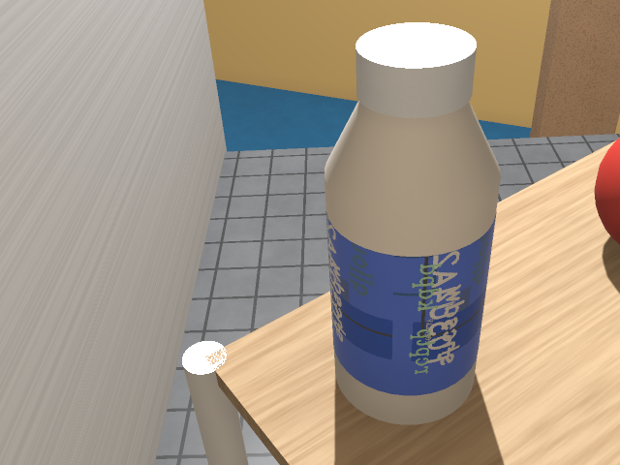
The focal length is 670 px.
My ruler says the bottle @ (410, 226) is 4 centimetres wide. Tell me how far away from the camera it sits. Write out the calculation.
Physical span = 4.0 cm (as stated)
Edges: (326, 223), (494, 223)
Span in the image = 494 - 326 = 168 px
Depth = focal length * physical span / span in the image = 670 * 4.0 / 168 = 16.0 cm
